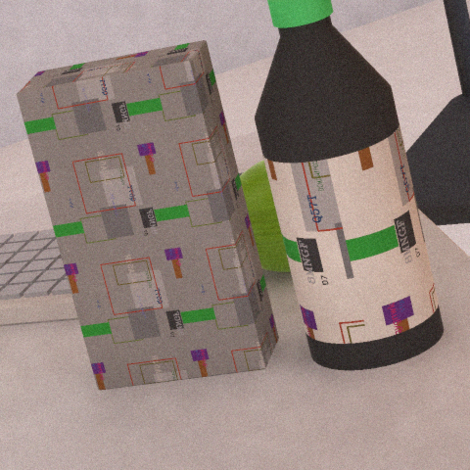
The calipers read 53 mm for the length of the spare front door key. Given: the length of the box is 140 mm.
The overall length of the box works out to 140 mm.
